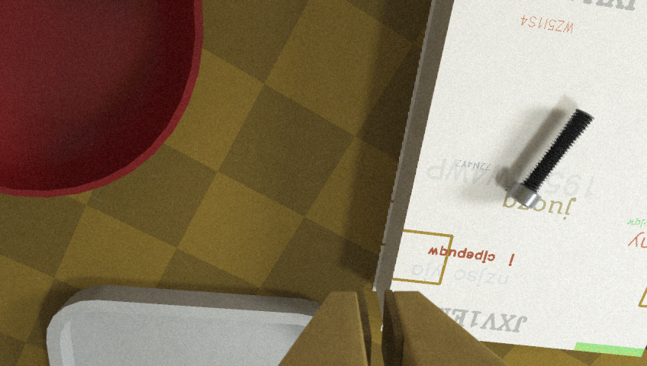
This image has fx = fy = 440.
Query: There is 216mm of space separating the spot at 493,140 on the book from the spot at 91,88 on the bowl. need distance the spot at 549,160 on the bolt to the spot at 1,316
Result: About 355mm.
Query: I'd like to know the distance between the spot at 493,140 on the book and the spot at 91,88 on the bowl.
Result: 216mm.
